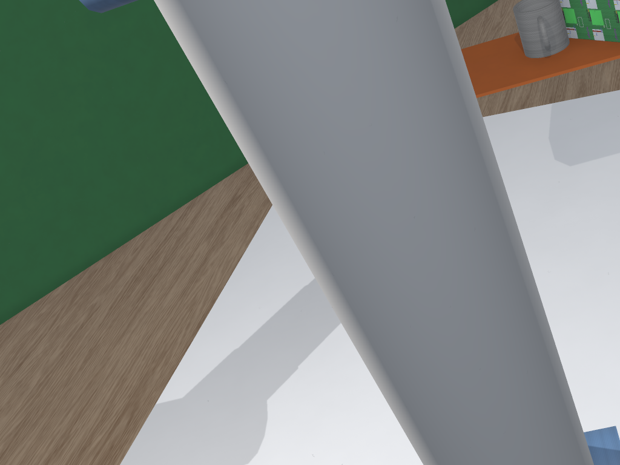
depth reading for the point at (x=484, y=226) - 21.4cm.
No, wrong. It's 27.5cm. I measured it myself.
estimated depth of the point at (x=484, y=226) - 27.5cm.
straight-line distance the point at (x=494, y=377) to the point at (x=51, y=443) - 306.3cm.
